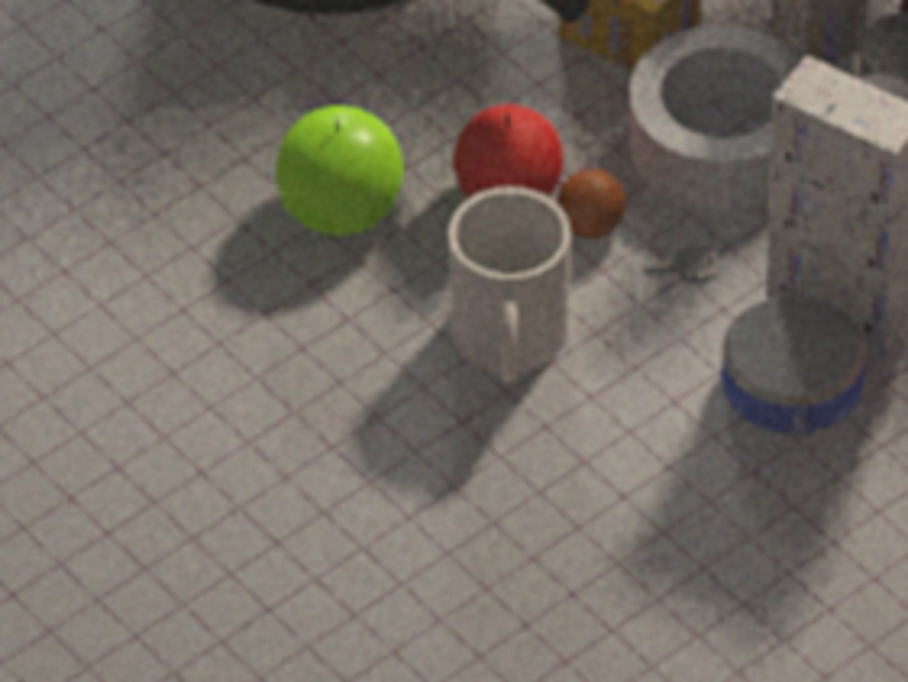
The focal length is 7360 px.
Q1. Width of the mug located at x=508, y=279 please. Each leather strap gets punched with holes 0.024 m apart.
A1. 0.07 m

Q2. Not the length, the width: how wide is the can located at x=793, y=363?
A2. 0.08 m

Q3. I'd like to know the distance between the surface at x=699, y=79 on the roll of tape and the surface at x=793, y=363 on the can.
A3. 0.25 m

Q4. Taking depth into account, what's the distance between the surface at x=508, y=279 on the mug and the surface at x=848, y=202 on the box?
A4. 0.21 m

